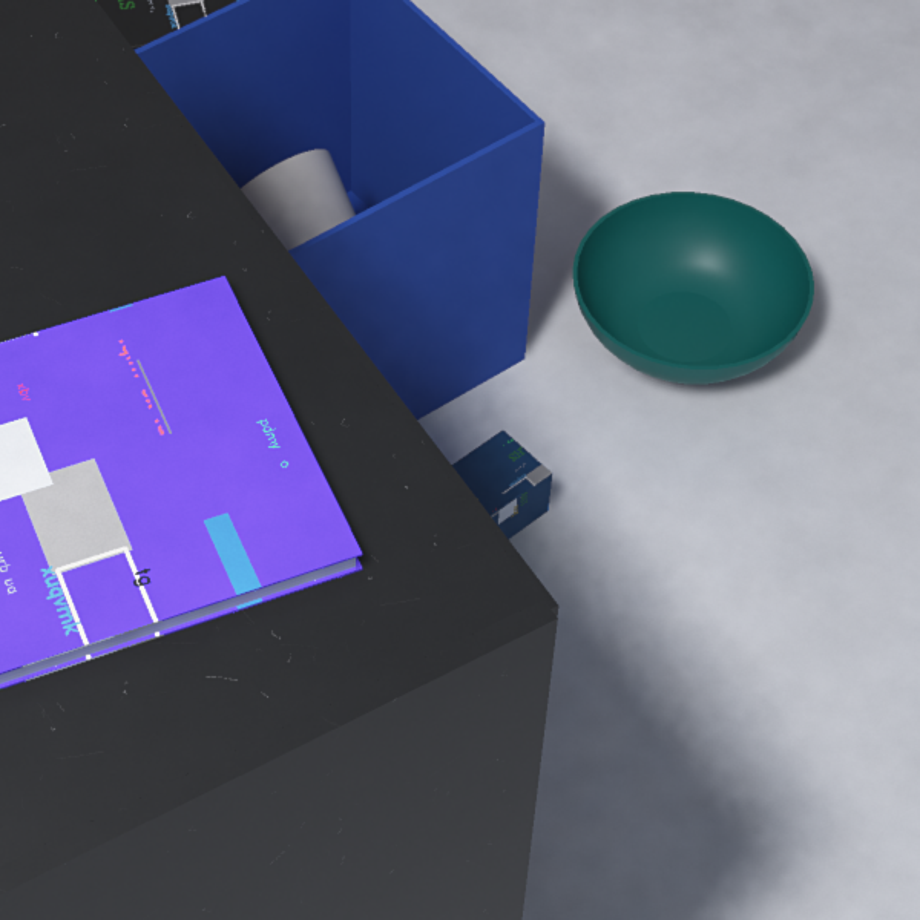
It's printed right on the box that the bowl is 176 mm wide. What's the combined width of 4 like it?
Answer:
704 mm
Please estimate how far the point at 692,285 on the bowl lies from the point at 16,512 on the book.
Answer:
949 mm
